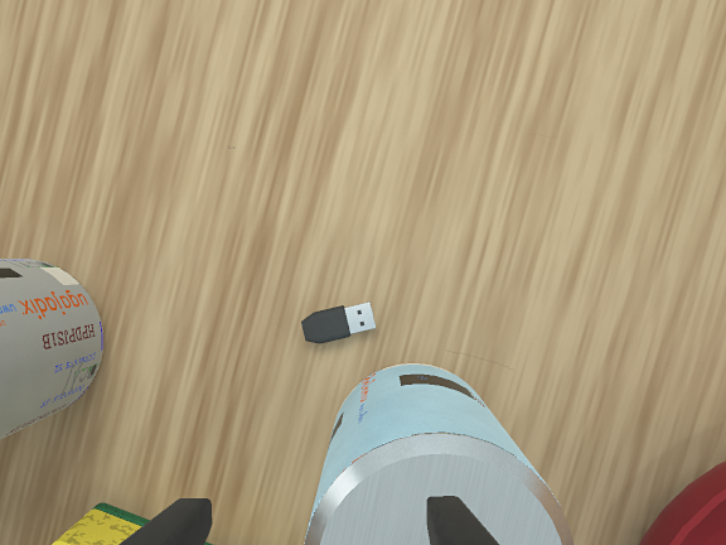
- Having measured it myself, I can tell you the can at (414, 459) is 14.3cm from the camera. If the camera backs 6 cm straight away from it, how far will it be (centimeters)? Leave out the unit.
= 20.3
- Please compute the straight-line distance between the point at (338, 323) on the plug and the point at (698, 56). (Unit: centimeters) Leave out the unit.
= 20.1
